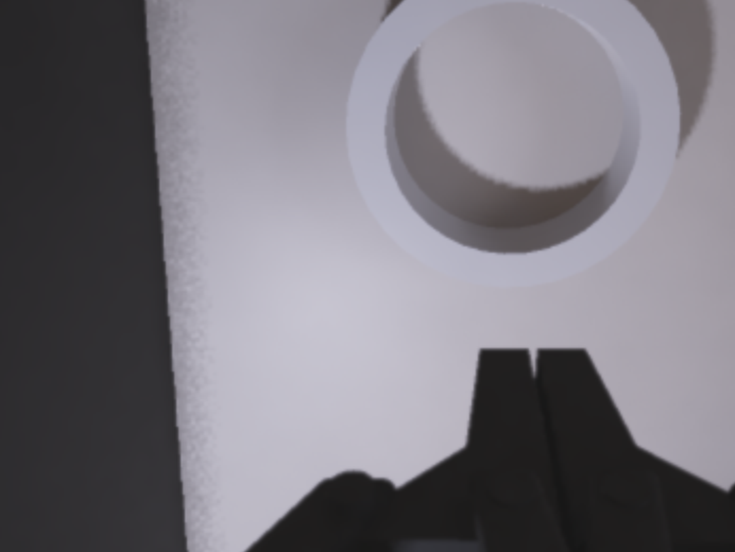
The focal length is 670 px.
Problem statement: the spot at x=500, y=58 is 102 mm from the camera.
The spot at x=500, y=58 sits 102 mm from the camera.
